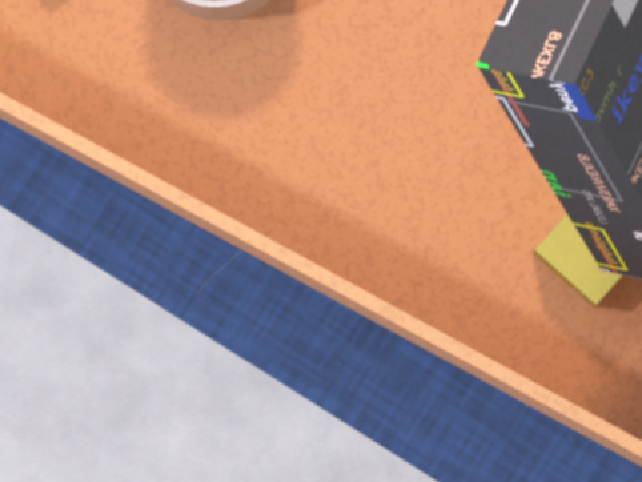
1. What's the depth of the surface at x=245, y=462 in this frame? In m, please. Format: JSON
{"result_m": 3.19}
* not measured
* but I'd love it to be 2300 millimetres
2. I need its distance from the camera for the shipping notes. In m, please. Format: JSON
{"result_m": 3.19}
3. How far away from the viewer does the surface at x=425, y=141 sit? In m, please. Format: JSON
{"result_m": 2.35}
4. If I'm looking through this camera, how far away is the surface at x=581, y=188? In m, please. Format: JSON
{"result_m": 2.12}
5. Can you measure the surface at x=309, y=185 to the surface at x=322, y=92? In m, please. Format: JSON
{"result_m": 0.05}
